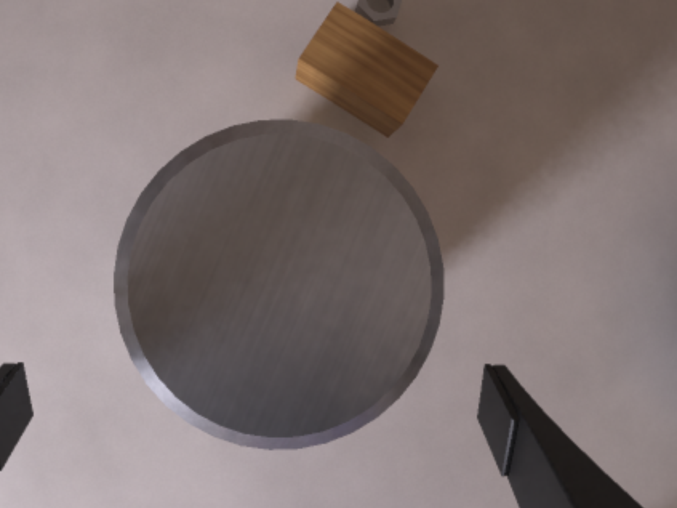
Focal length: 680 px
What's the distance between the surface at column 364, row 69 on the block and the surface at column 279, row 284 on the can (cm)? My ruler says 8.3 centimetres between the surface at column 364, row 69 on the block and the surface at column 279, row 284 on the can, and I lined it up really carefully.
8.3 centimetres
